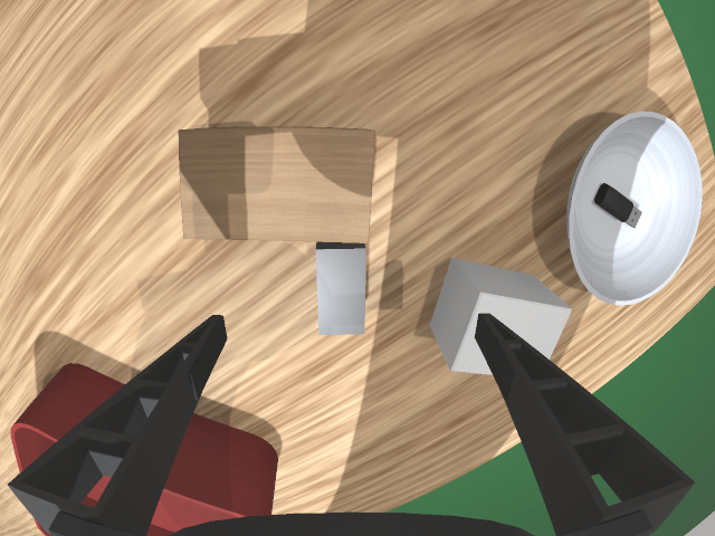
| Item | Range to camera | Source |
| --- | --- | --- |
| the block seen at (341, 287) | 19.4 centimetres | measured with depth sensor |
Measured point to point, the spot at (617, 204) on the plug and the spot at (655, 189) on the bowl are 4.3 centimetres apart.
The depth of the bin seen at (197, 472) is 20.6 centimetres.
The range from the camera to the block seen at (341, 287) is 19.4 centimetres.
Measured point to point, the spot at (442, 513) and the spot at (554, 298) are 162.7 centimetres apart.
